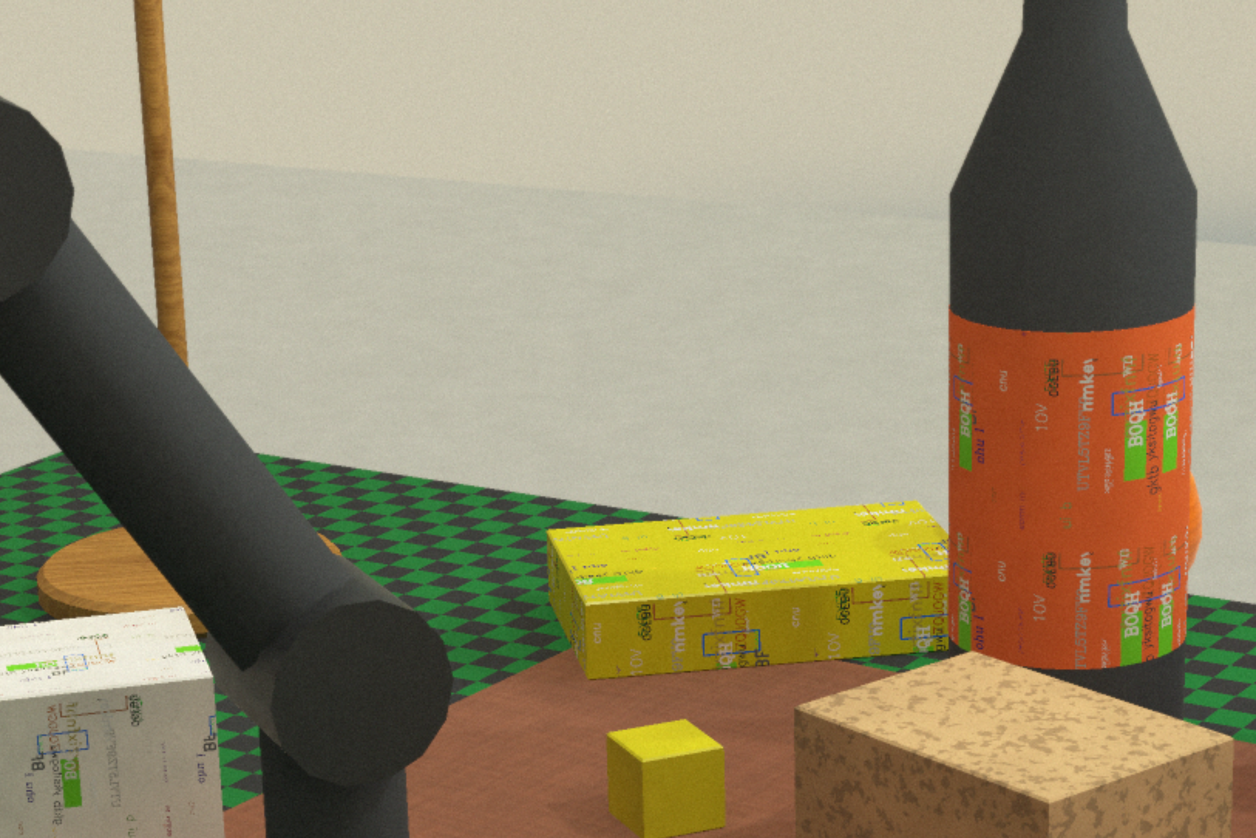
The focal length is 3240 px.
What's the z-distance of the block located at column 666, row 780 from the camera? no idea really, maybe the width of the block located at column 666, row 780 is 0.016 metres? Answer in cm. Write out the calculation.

Physical size ≈ 3.7 cm
Endpoints: (609, 790), (723, 770)
Size in the image = √((723 - 609)² + (790 - 770)²) = 116 px
Depth = focal length · physical size / size in the image = 3240 · 3.7 / 116 = 103.3 cm
